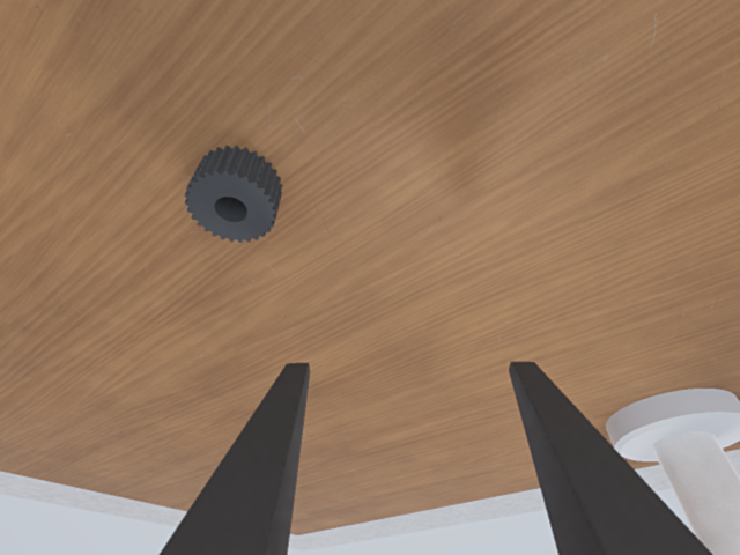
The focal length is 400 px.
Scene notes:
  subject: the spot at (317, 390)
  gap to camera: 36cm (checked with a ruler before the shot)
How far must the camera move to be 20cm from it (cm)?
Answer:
16cm
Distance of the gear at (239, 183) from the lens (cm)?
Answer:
17.4cm
